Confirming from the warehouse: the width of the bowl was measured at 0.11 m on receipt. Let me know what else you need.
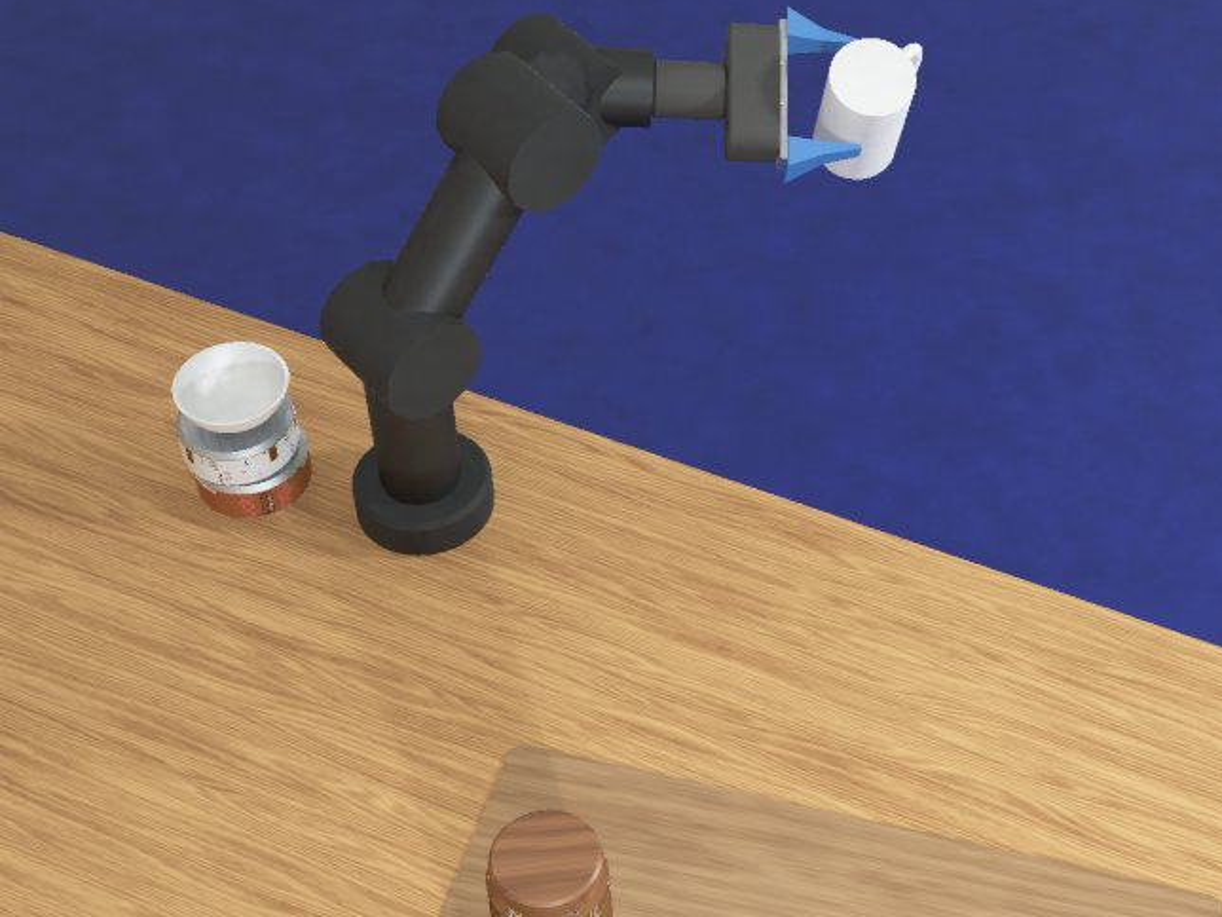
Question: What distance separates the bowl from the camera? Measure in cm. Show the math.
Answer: Actual span = 11.0 cm (given)
Edges: (173, 387), (287, 387)
Span in the image = 287 - 173 = 114 px
Focal length: about 2490 px
Distance from the camera = focal length * actual span / span in the image = 2490 * 11.0 / 114 = 240.3 cm
